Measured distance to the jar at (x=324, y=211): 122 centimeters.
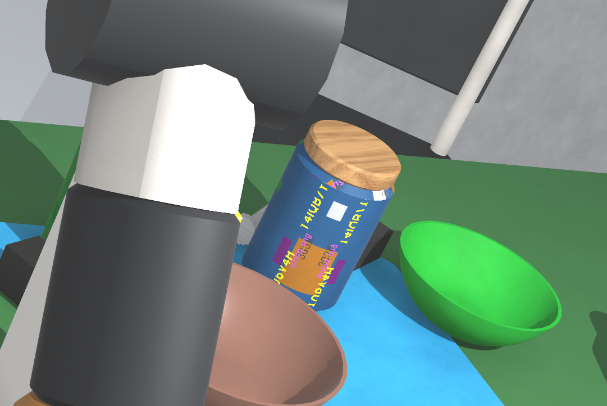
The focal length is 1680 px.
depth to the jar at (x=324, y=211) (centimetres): 122
